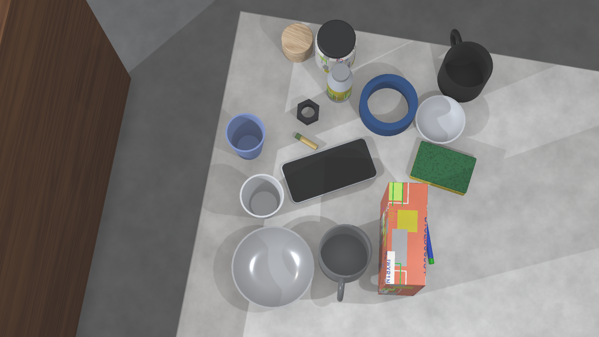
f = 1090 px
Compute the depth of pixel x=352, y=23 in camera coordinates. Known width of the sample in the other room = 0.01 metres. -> about 2.7 metres
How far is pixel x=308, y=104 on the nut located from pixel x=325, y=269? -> about 0.31 metres
